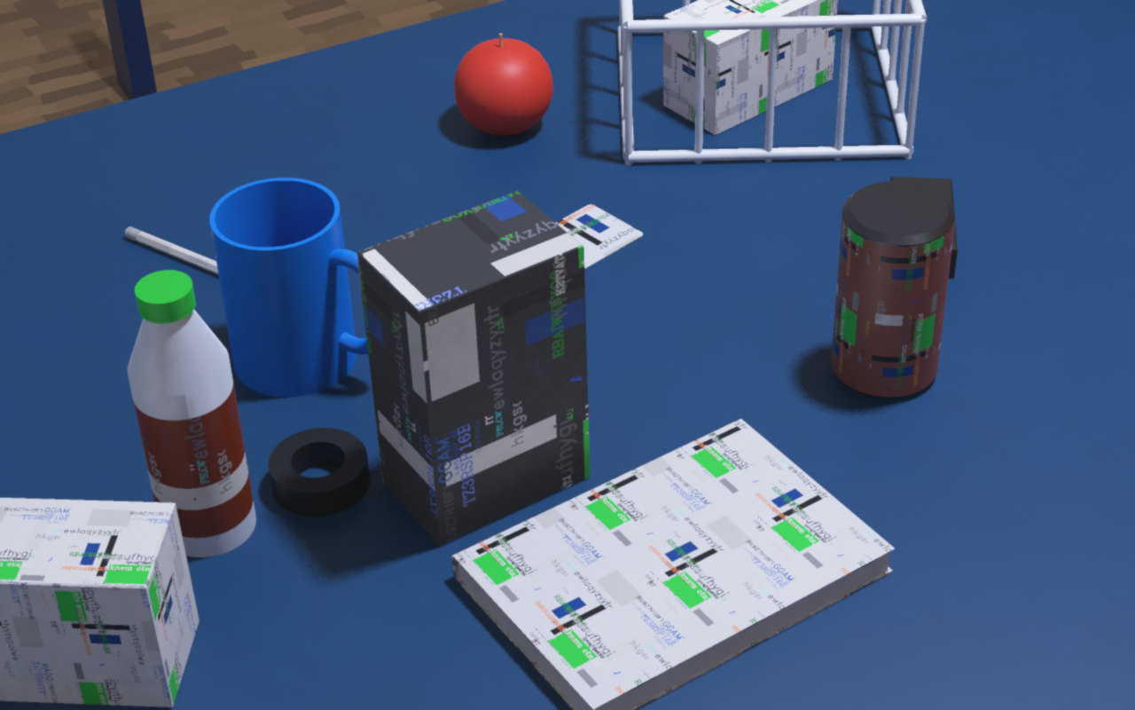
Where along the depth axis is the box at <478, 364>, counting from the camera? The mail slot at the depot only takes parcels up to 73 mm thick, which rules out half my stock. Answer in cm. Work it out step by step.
True span ≈ 18.1 cm
Opposite edges: (465, 210), (500, 518)
Apparent span = √((500 - 465)² + (518 - 210)²) = 310 px
Focal length ≈ 1940 px
Distance = focal length × true span / apparent span = 1940 × 18.1 / 310 = 113.3 cm
